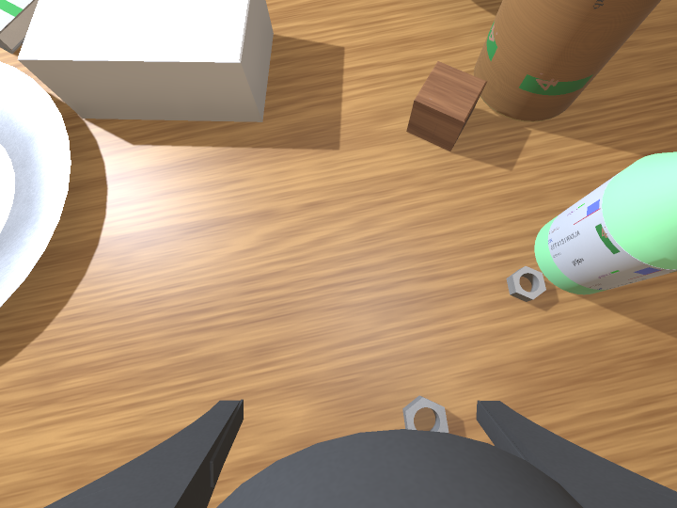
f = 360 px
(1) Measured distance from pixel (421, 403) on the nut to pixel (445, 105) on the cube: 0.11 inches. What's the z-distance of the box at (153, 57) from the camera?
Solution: I'd estimate 7.5 inches.
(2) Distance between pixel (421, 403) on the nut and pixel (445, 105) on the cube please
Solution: Roughly 6.2 inches. The 0.11 inches figure must have the wrong number or unit.
